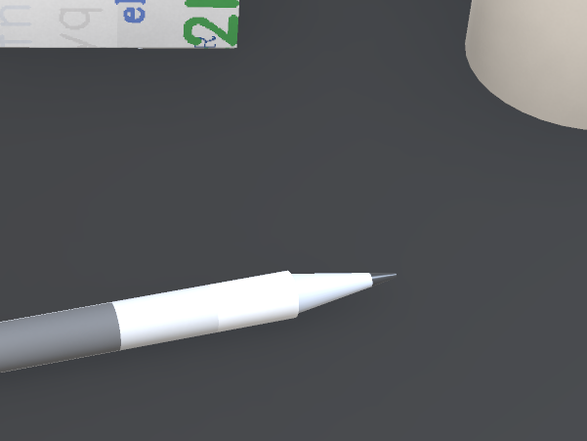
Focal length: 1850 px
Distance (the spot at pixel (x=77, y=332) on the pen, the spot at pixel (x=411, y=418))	6.9 cm
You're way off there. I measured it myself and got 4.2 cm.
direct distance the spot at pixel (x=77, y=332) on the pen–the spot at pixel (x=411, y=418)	4.2 cm
